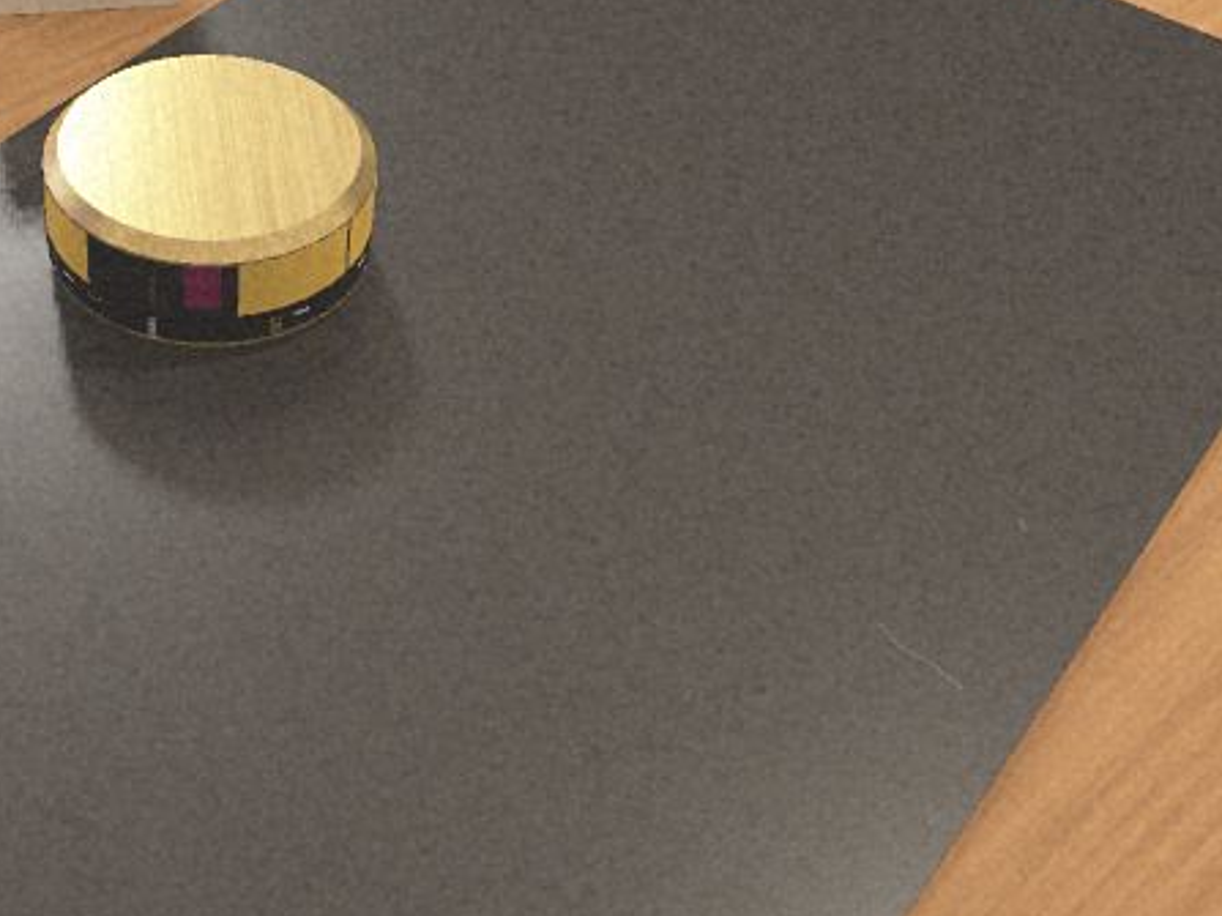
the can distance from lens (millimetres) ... 503
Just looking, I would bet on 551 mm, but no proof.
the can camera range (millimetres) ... 503
